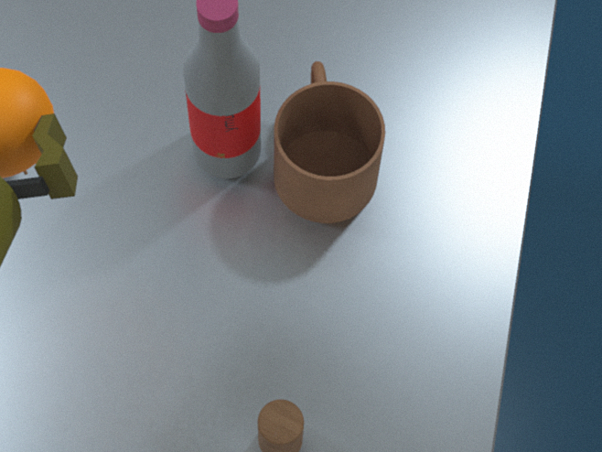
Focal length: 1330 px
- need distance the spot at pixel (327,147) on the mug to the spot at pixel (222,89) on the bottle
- 17cm
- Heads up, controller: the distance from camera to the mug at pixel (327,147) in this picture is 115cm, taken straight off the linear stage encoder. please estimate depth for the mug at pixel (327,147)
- 115cm
